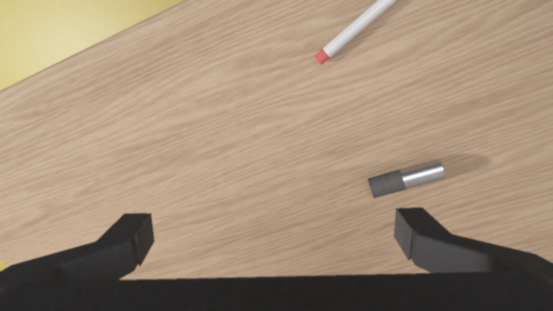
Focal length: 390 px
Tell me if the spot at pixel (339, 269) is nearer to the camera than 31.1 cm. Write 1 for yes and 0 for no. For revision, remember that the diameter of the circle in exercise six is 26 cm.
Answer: 0
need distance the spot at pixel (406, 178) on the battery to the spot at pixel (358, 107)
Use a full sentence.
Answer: The vector from the spot at pixel (406, 178) on the battery to the spot at pixel (358, 107) has a length of 8.2 cm.
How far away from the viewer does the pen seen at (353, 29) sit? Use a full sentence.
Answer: The camera sees the pen seen at (353, 29) at a depth of 34.1 cm.
